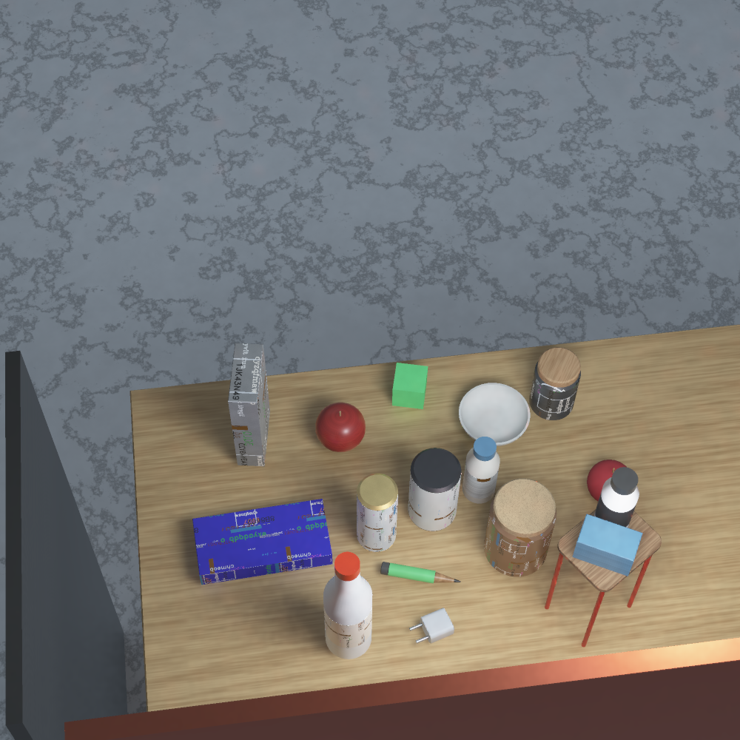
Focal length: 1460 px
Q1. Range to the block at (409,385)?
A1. 2.04 m

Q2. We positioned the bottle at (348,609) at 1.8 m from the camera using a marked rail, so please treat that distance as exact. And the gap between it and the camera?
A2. 1.8 m

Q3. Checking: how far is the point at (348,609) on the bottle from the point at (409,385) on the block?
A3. 0.41 m

